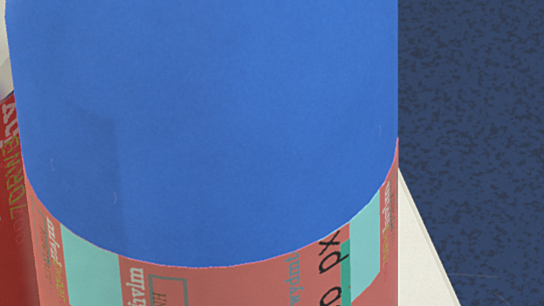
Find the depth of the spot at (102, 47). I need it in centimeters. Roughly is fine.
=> 50 cm.
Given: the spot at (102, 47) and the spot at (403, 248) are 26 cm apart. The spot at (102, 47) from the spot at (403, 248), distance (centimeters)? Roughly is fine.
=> 26 cm.
